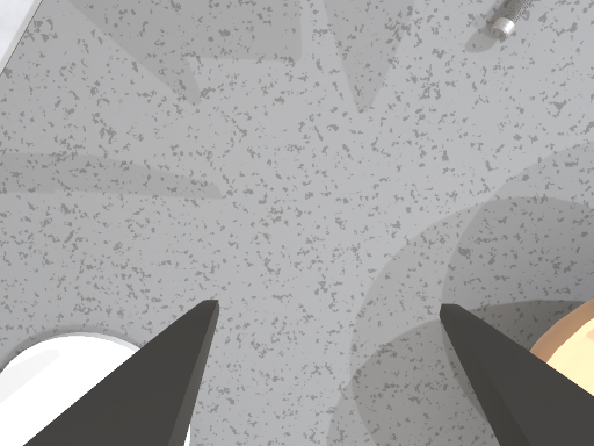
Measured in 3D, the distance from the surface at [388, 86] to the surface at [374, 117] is 14 millimetres.
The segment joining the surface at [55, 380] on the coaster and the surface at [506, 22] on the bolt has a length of 244 millimetres.
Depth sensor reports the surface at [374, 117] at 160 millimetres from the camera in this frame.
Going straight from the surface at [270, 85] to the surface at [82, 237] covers 114 millimetres.
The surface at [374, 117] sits 160 millimetres from the camera.
